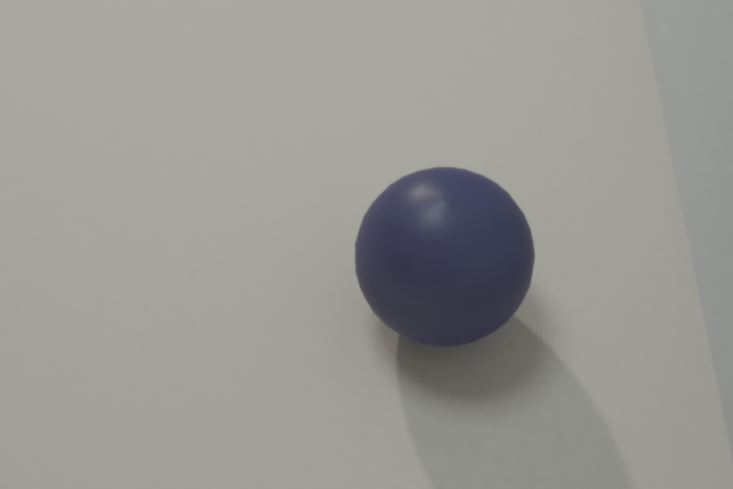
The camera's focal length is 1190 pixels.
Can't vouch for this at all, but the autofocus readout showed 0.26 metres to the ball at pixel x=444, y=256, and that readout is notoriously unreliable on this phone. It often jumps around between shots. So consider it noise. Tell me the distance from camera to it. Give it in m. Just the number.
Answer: 0.29
